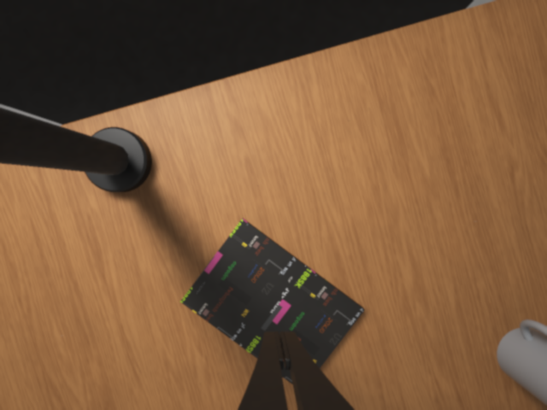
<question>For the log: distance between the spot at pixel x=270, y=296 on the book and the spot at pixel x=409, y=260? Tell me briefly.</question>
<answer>Around 8.2 inches, point to point.</answer>
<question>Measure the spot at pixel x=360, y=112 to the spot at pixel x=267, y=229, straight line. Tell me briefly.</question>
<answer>About 8.4 inches apart.</answer>
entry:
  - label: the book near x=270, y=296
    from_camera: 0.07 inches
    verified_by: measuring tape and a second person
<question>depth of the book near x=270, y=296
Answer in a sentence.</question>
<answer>I think there's been a mix-up: it looks like 16.2 inches, not 0.07 inches.</answer>
